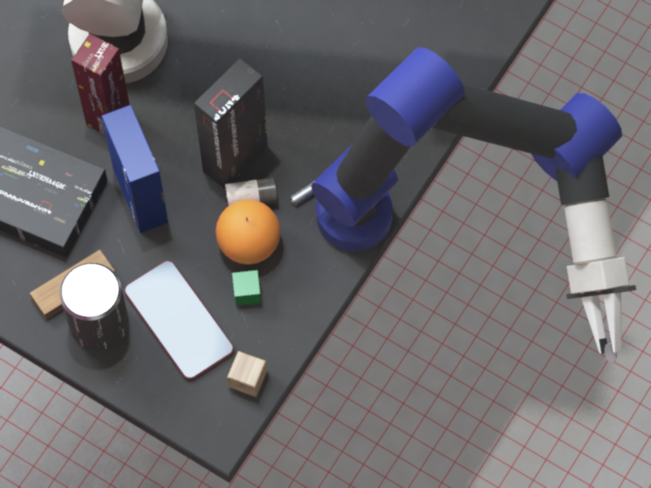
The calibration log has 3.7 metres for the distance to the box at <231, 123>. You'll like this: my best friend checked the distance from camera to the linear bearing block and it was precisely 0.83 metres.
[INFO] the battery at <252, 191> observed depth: 3.83 metres.
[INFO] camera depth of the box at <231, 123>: 3.7 metres.
